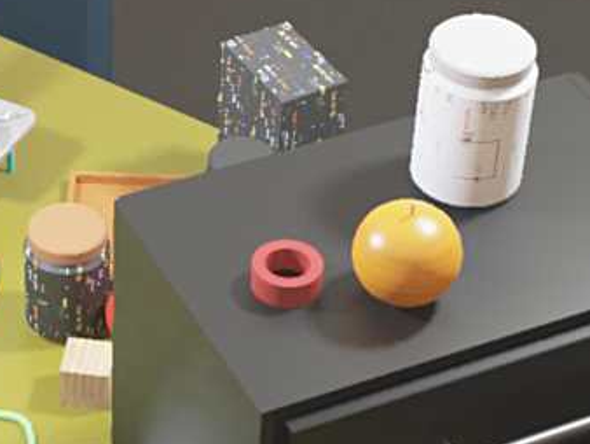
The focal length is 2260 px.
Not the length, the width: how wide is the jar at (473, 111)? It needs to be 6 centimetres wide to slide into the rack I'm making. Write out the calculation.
Distance ≈ 157.7 cm
Opposite edges: (420, 102), (527, 119)
Size in the image = sqrt((527 - 420)^2 + (119 - 102)^2) = 108 px
True size = distance * size in the image / focal length = 157.7 * 108 / 2260 = 7.5 cm
